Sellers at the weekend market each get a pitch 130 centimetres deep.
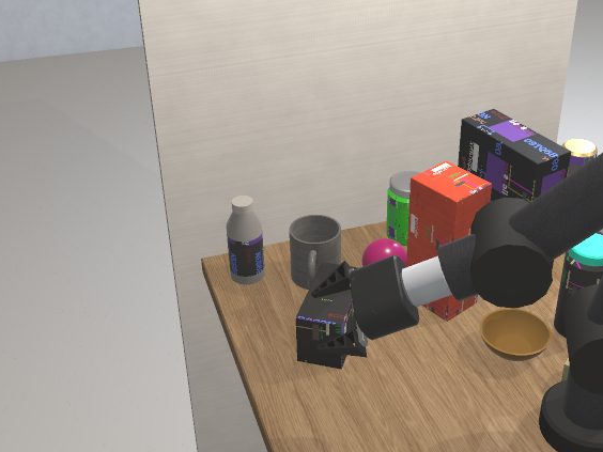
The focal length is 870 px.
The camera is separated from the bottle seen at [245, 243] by 123.8 centimetres.
